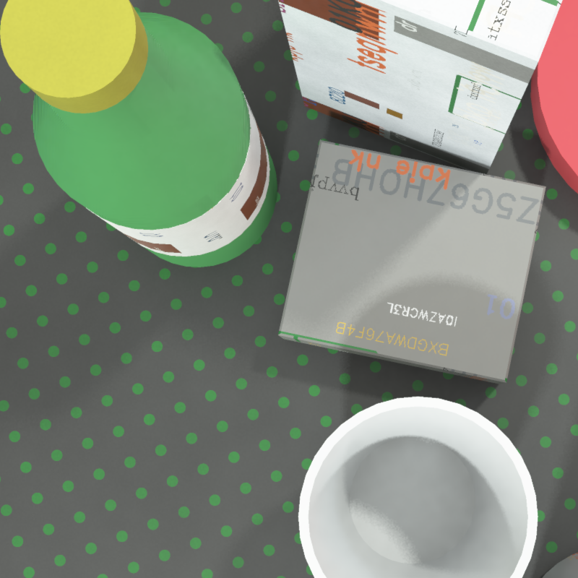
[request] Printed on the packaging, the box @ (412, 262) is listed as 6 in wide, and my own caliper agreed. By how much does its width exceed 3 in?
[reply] Going by the figure you gave, it's 3 in.
